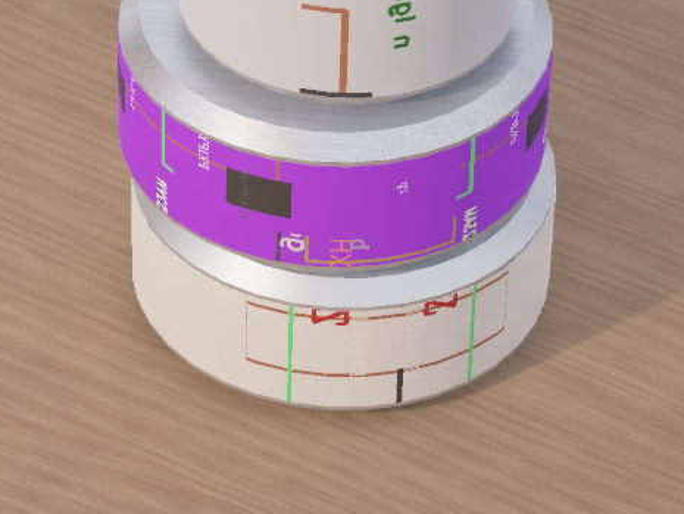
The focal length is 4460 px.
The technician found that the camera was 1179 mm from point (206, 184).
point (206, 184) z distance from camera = 1179 mm
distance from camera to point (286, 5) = 1145 mm
